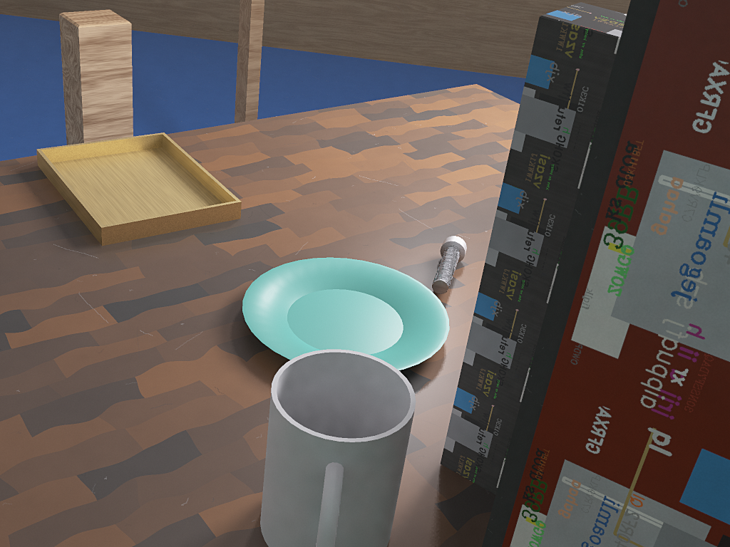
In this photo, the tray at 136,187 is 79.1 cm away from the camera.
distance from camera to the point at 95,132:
160.6 cm
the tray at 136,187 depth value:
79.1 cm
